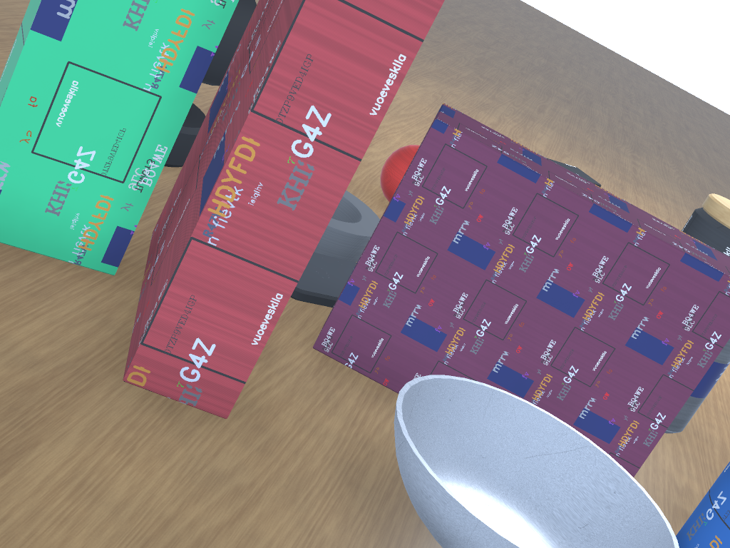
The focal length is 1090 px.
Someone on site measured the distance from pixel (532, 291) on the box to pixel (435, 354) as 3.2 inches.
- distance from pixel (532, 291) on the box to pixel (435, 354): 3.2 inches
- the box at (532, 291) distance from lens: 28.7 inches
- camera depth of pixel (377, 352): 29.8 inches
